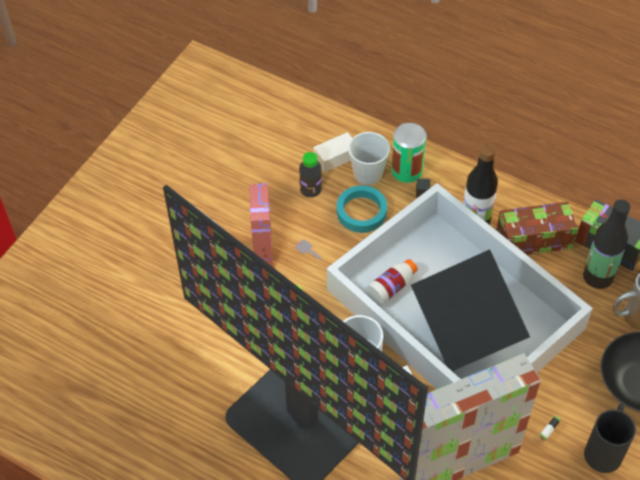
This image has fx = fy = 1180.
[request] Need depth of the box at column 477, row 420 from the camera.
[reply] Around 1.9 m.
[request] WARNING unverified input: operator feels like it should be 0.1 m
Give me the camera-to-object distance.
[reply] It's about 1.9 m away.
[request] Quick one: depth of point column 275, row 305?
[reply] 1.8 m or so.
